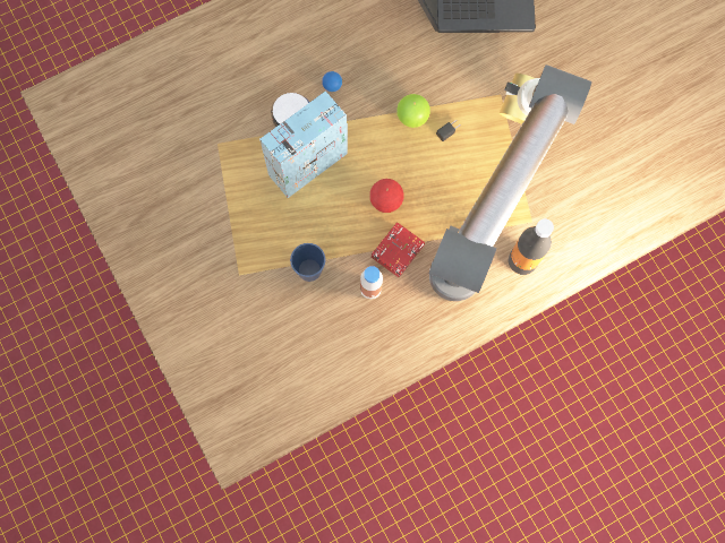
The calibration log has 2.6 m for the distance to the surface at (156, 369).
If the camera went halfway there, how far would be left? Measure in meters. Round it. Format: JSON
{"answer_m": 1.3}
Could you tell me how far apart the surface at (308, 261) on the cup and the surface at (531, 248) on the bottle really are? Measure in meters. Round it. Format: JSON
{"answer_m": 0.5}
